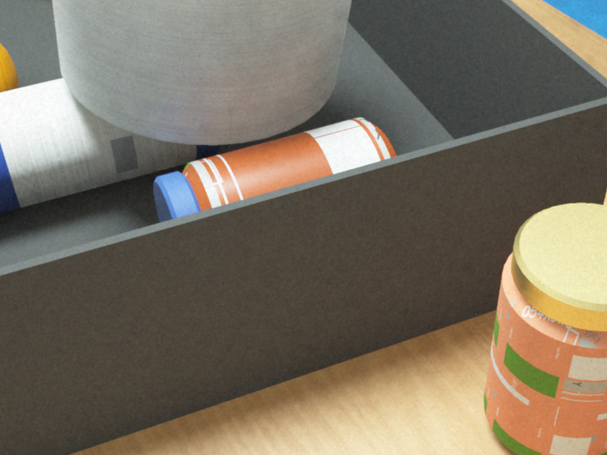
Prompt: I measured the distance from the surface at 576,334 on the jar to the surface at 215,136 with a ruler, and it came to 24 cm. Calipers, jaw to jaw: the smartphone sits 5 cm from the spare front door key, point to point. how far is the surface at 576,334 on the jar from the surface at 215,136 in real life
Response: It's 24 cm.

